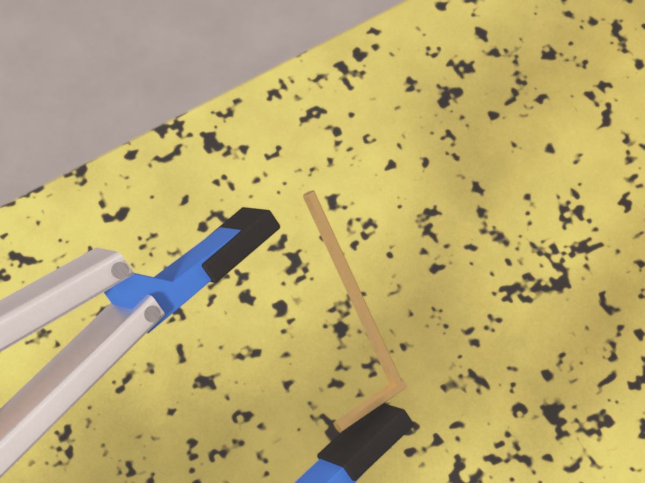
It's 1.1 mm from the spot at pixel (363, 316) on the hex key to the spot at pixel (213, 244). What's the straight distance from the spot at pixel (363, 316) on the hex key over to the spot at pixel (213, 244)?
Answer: I think there's been a mix-up: it looks like 54 mm, not 1.1 mm.
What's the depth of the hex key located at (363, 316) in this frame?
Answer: roughly 481 mm
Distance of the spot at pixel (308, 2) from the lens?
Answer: roughly 1811 mm
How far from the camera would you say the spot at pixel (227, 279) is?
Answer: roughly 756 mm
